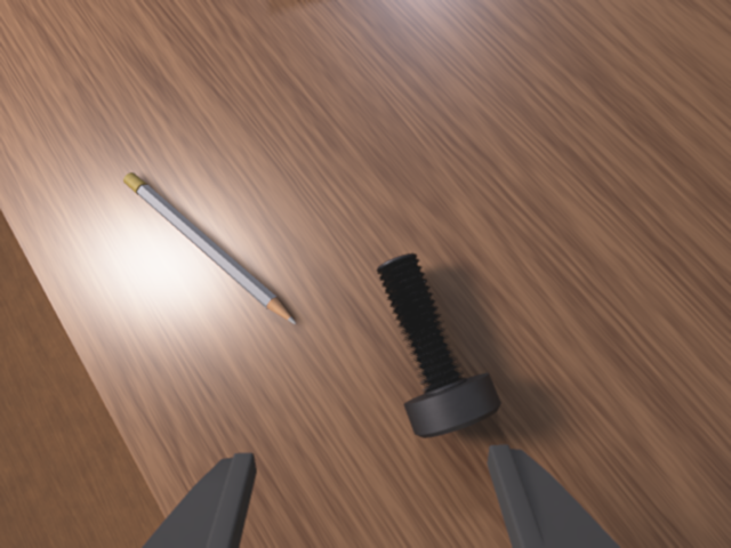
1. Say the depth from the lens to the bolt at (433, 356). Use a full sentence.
The bolt at (433, 356) is at a depth of 19.4 centimeters.
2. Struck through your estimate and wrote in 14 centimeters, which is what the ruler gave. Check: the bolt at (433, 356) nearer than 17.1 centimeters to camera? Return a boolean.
True
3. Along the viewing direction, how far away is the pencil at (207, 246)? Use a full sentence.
The camera is separated from the pencil at (207, 246) by 17.8 centimeters.
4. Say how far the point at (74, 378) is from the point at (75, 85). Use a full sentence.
In the real scene, the point at (74, 378) and the point at (75, 85) are separated by 98.5 centimeters, point to point.
